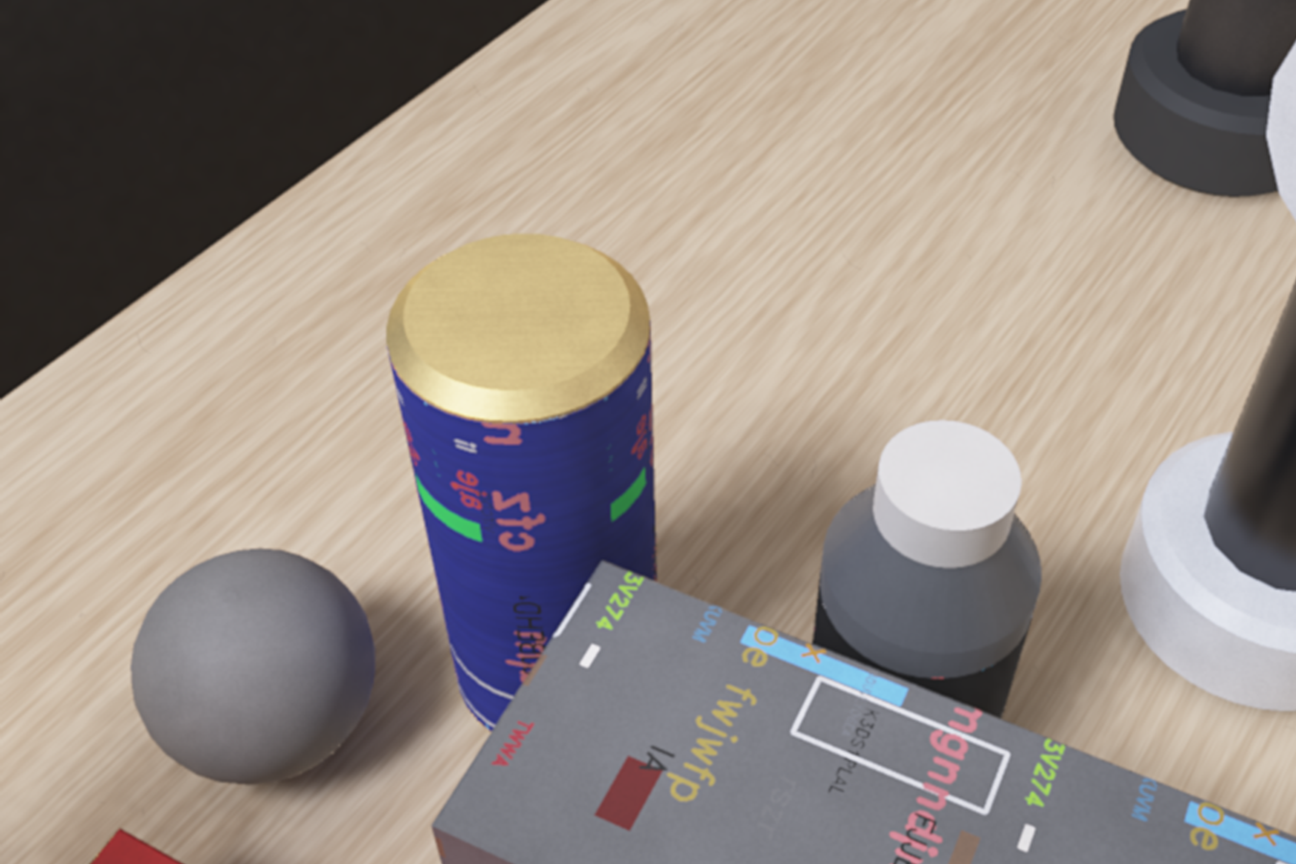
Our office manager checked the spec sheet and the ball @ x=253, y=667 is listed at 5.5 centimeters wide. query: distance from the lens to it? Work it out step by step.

Real size ≈ 5.5 cm (your figure)
Edges: (130, 667), (374, 667)
Apparent size = 374 - 130 = 244 px
Focal length ≈ 1510 px
Depth = focal length * real size / apparent size = 1510 * 5.5 / 244 = 34.0 cm
